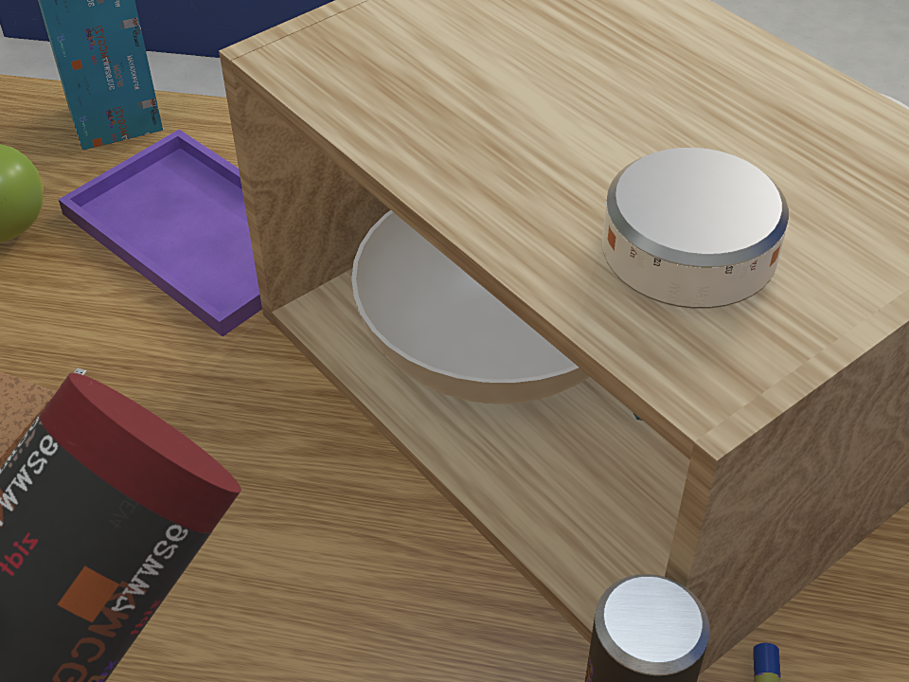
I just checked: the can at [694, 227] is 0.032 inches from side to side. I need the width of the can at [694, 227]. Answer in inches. 0.032 inches can't be right. It looks like about 3.2 inches.
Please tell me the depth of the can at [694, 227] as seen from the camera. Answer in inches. 22.4 inches
